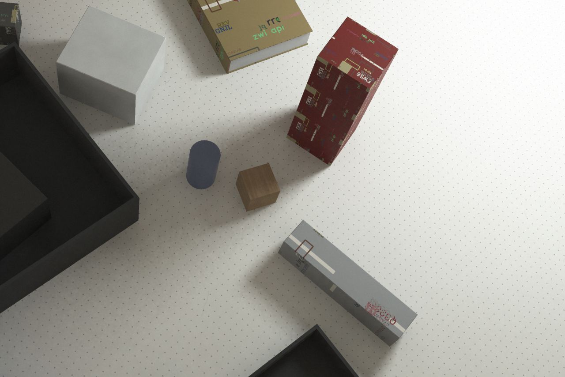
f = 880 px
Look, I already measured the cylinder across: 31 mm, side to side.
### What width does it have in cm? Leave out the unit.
3.1

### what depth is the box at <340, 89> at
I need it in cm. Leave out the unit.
86.3

